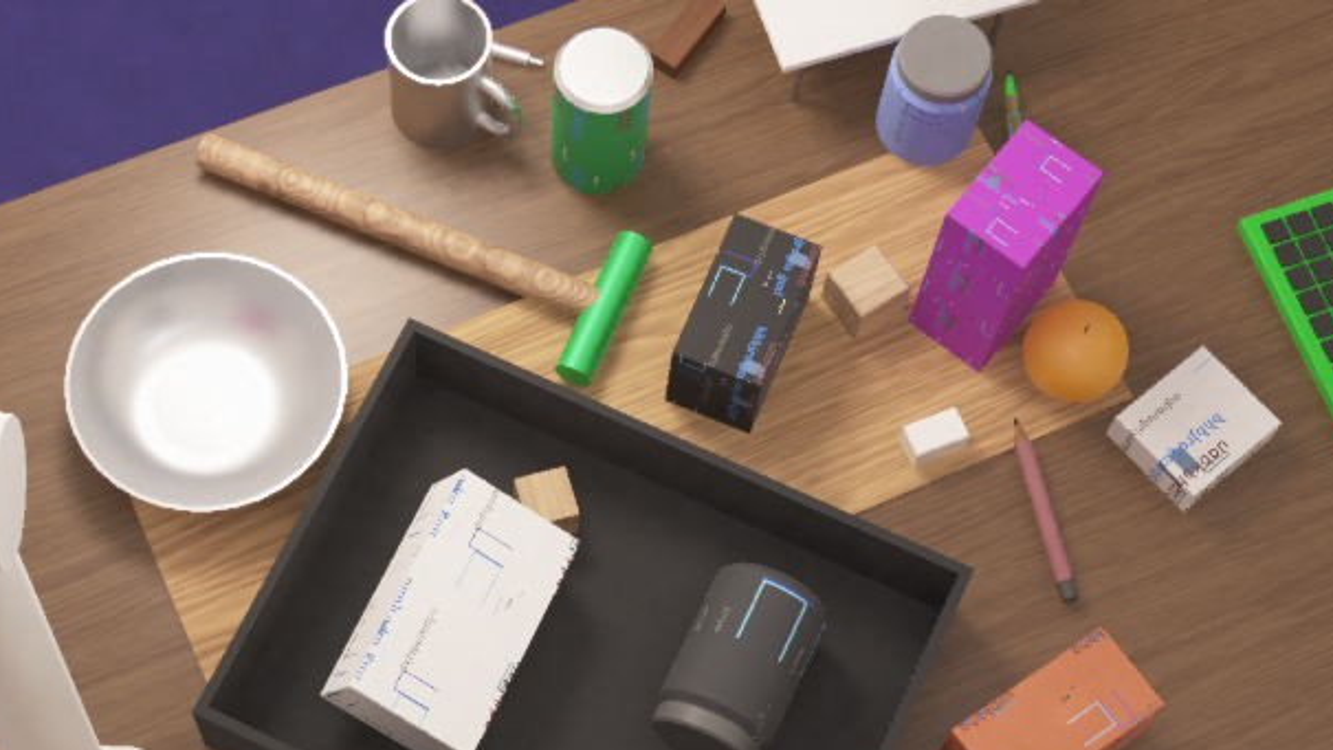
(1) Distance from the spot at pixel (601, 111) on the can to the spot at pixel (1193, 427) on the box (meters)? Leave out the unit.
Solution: 0.45
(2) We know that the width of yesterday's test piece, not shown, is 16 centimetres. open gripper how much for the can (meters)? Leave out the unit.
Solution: 0.06
